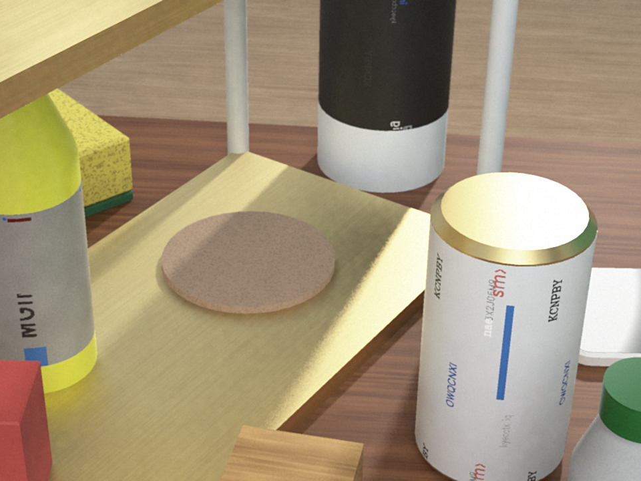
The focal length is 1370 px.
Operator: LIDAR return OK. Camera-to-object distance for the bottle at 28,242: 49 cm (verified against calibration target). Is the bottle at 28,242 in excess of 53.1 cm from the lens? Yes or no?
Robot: No.
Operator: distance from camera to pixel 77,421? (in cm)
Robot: 51.4 cm.
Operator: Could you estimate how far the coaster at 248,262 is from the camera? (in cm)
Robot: The camera is 59.9 cm from the coaster at 248,262.
